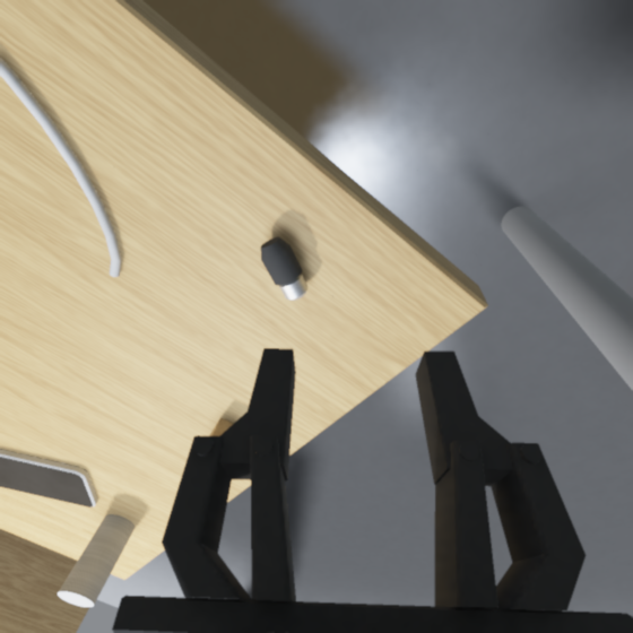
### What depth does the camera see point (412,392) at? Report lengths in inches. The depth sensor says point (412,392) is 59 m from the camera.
About 59 in, going by the photo. Is 59 m a typo?

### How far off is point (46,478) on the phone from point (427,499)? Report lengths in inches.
Around 75.2 in.

